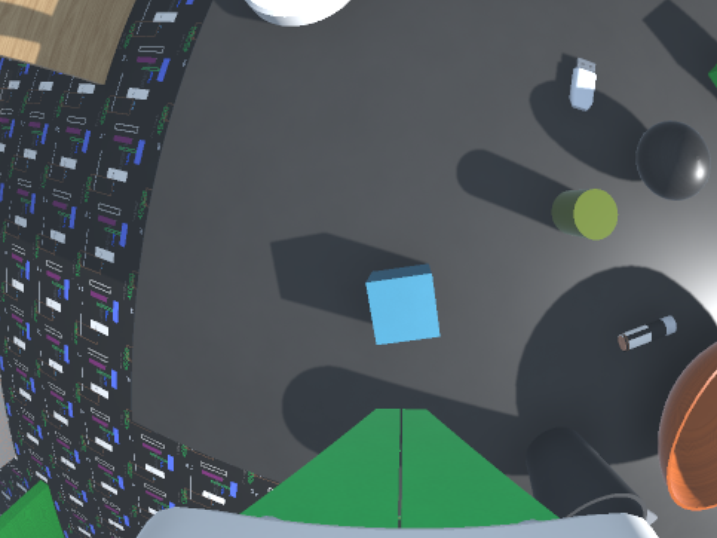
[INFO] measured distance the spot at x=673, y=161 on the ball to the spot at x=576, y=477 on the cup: 21 cm
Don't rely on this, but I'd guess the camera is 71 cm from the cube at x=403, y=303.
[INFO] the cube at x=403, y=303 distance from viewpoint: 24 cm
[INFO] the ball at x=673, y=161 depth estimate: 19 cm
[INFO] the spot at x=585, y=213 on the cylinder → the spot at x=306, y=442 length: 27 cm
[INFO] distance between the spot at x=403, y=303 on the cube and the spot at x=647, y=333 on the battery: 19 cm
